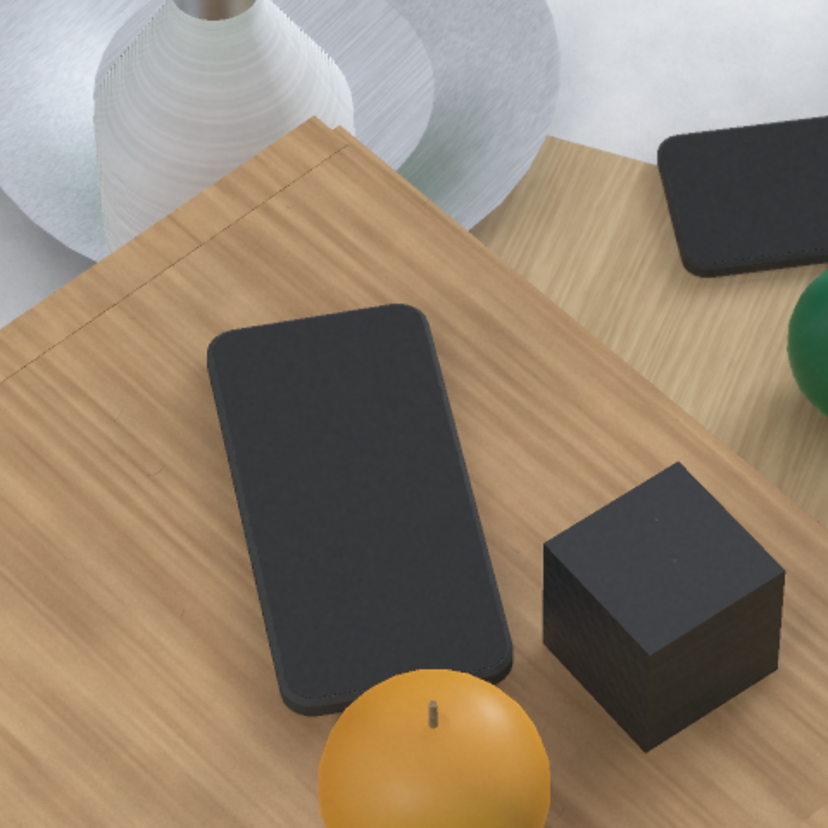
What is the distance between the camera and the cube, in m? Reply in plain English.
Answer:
In camera coordinates, the cube has a depth of 1.39 m.
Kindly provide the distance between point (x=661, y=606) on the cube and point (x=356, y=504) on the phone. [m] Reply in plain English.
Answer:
Taking depth into account, point (x=661, y=606) on the cube and point (x=356, y=504) on the phone are 0.12 m apart.
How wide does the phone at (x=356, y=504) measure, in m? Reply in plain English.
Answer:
The phone at (x=356, y=504) measures 0.07 m across.
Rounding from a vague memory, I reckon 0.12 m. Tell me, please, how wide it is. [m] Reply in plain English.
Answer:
Measured across, the phone at (x=356, y=504) comes to 0.07 m.
